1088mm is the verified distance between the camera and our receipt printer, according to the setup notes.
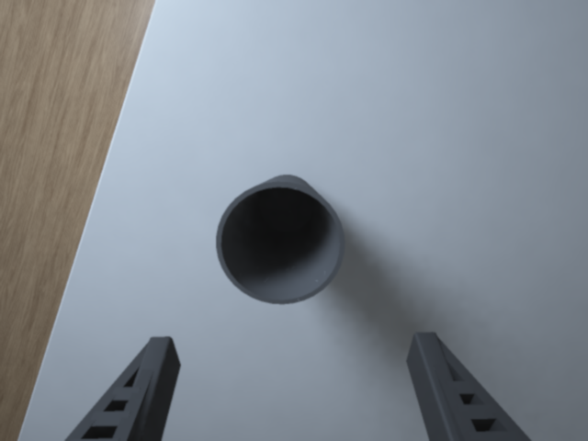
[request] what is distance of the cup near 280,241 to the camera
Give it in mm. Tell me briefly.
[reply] Around 296mm.
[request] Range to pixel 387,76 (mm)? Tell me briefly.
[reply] About 287mm.
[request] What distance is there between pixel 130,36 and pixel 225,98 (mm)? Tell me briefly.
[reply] About 765mm, straight-line.
